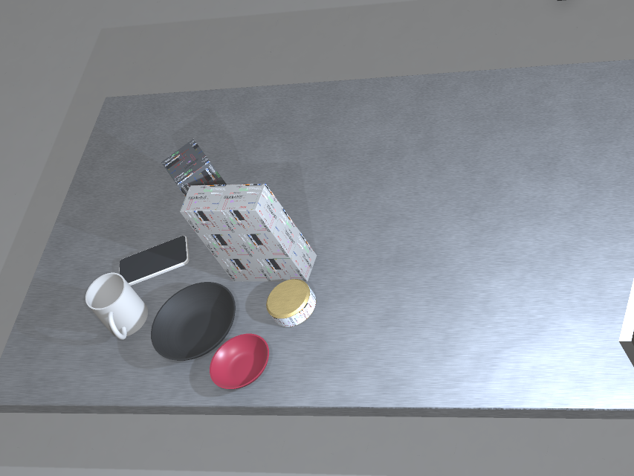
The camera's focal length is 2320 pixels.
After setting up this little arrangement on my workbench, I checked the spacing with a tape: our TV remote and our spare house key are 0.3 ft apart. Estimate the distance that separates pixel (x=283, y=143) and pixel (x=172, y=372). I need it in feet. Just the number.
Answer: 1.7
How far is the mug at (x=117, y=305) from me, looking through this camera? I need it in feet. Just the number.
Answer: 13.7
